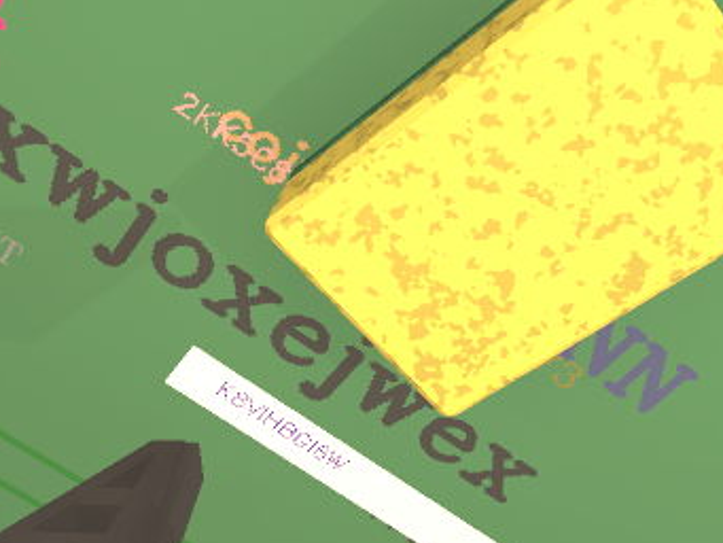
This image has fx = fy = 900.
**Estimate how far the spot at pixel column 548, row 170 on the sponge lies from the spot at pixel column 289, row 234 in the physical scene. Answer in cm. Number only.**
5

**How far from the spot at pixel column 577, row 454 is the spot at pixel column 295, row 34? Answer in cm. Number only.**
12.3

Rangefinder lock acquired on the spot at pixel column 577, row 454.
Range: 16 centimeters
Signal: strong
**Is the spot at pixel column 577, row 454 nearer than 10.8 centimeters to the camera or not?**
no

